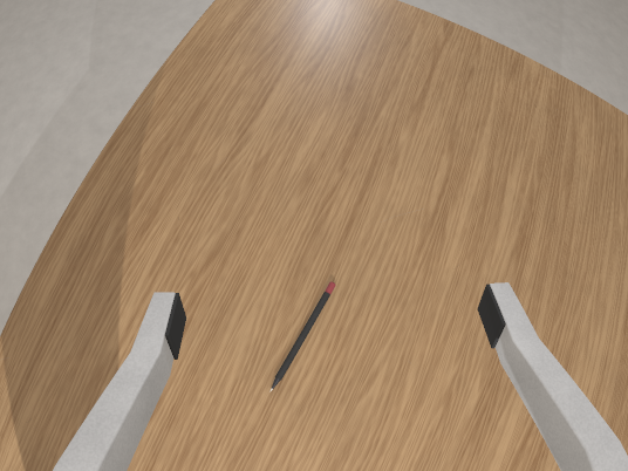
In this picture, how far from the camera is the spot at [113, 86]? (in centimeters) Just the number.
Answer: 154.5
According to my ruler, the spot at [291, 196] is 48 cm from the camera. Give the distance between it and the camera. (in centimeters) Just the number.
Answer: 48
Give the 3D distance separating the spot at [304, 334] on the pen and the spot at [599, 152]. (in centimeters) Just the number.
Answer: 49.1
